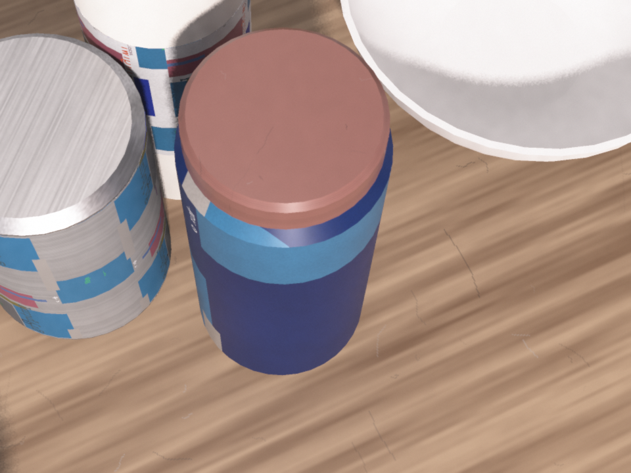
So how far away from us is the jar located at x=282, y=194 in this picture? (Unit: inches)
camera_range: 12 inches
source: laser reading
12 inches.
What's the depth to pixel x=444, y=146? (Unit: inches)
19 inches.
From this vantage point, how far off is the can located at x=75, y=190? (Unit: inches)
13.8 inches.
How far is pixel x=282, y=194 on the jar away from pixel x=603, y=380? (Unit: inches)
7.7 inches.
